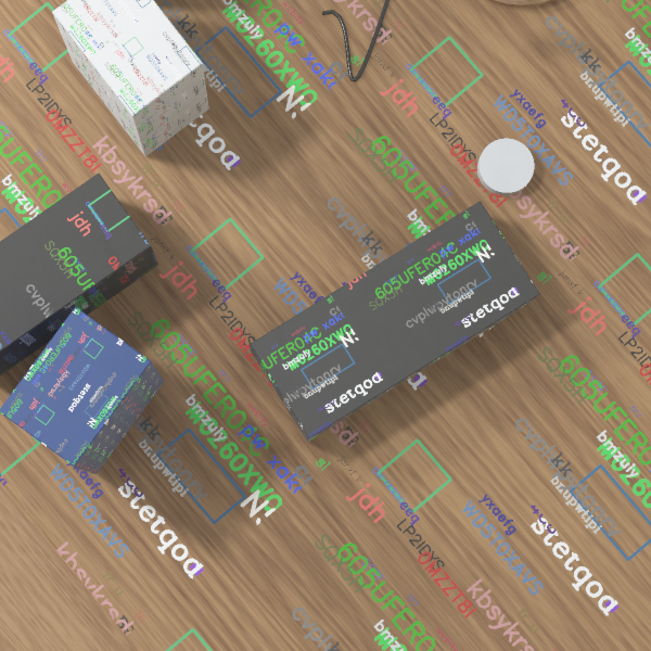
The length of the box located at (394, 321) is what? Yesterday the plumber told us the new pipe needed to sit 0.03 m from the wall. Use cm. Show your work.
Distance from the camera ≈ 145.6 cm
Edges: (278, 393), (510, 247)
Apparent size = √((510 − 278)² + (393 − 247)²) = 274 px
Focal length ≈ 1970 px
True size = distance from the camera × apparent size / focal length = 145.6 × 274 / 1970 = 20.3 cm
